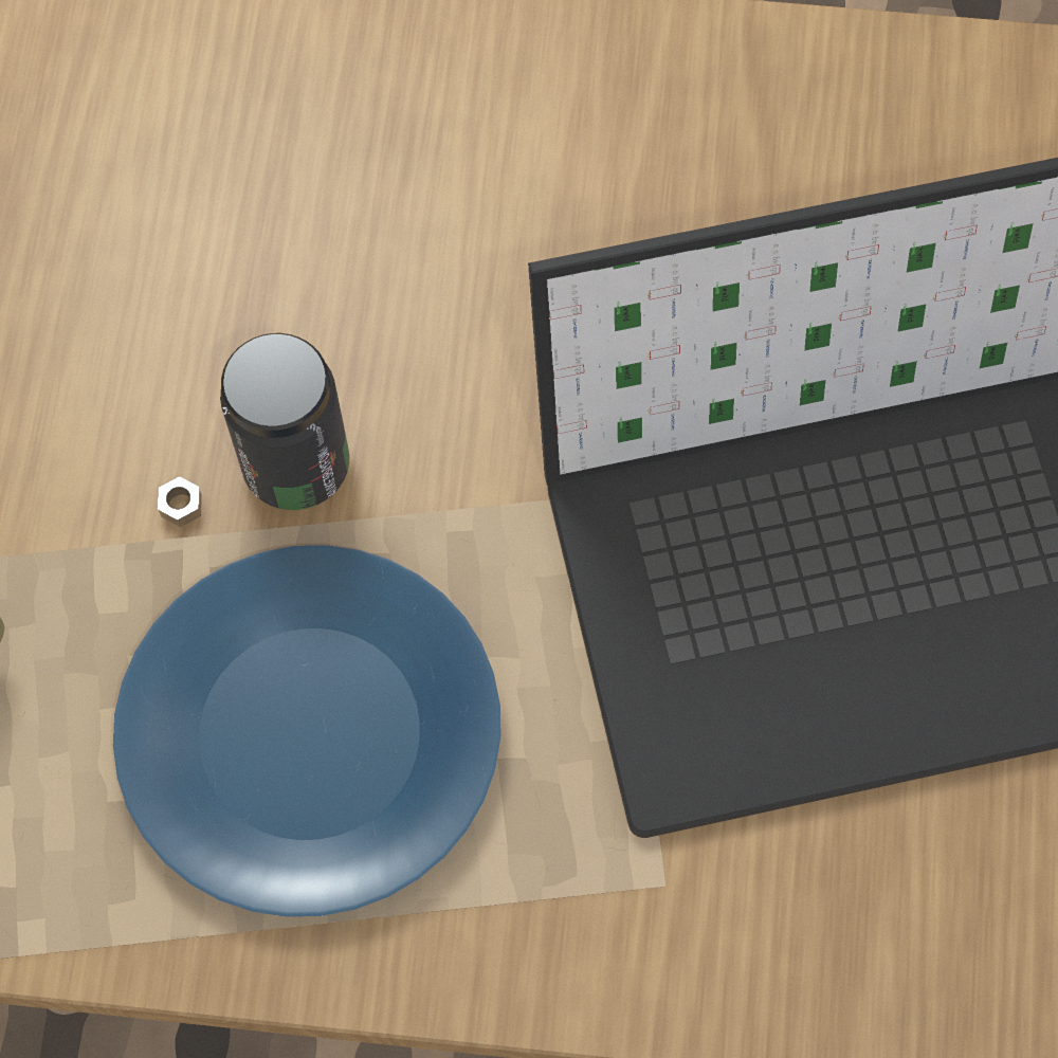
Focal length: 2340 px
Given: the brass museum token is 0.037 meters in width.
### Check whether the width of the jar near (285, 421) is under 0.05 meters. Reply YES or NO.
NO

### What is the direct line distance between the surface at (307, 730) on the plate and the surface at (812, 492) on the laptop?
about 0.35 meters

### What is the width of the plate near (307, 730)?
about 0.24 meters

